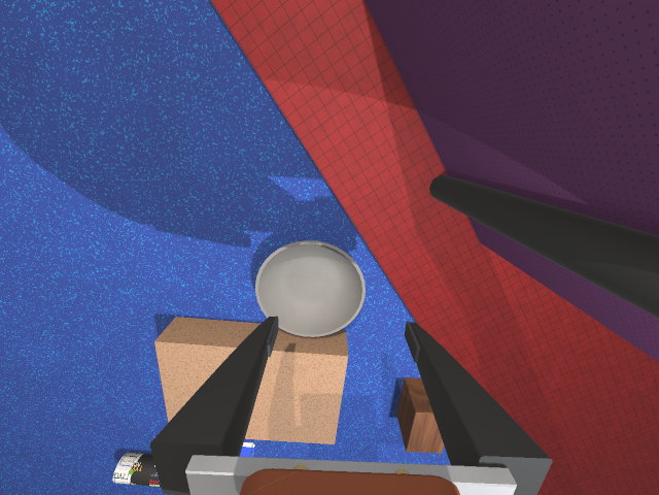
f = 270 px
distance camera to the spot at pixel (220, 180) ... 25 cm
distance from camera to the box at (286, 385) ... 29 cm
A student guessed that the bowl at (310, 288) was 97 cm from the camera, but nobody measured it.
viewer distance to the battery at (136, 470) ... 36 cm
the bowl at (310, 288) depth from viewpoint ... 29 cm
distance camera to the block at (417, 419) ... 30 cm
